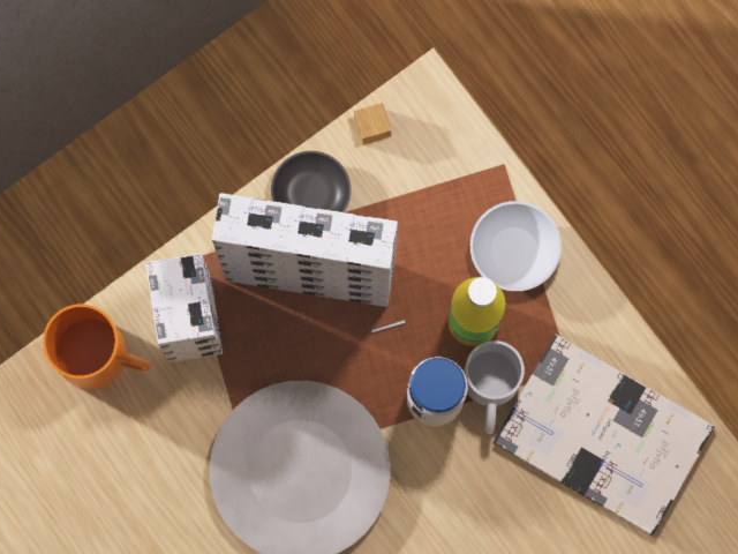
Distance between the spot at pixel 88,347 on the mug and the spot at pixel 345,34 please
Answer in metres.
0.9

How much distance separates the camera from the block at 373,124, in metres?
2.9

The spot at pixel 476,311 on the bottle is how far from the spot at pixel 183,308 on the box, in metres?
0.3

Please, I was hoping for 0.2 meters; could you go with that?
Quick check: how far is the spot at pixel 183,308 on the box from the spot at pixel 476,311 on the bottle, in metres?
0.3

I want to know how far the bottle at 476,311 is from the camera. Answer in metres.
2.8

